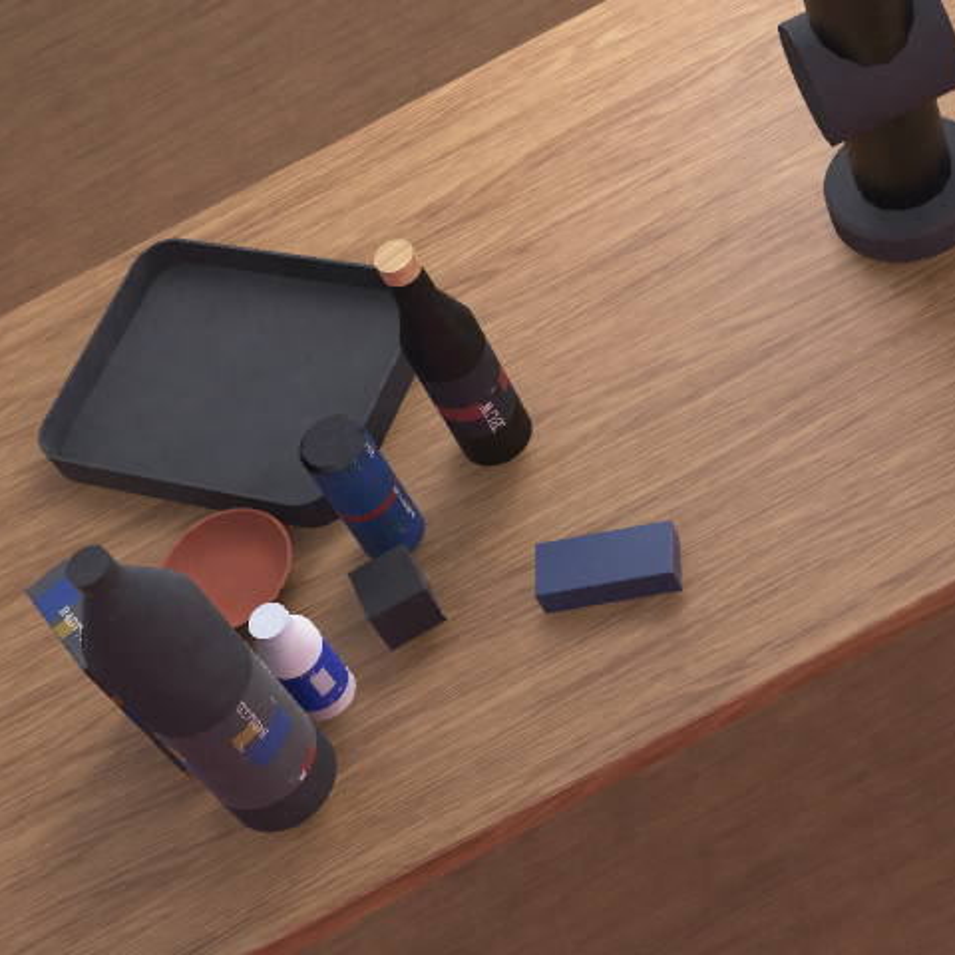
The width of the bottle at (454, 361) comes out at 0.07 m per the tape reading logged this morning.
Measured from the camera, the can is 2.01 m away.
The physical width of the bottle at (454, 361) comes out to 0.07 m.
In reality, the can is 0.06 m wide.
